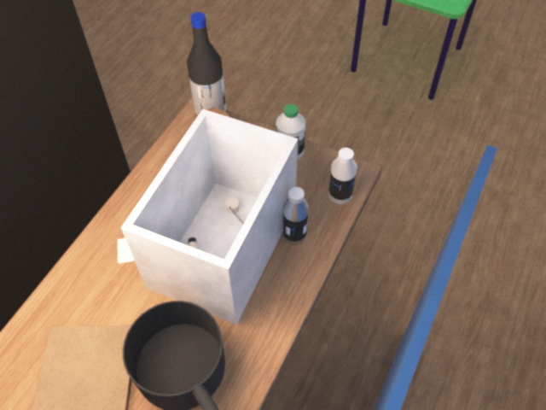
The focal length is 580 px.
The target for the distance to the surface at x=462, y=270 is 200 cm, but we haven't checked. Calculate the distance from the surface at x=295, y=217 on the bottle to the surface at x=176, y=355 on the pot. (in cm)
Straight-line distance, the surface at x=295, y=217 on the bottle to the surface at x=176, y=355 on the pot: 34 cm.
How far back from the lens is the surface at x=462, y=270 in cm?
The z-distance from the camera to the surface at x=462, y=270 is 211 cm.
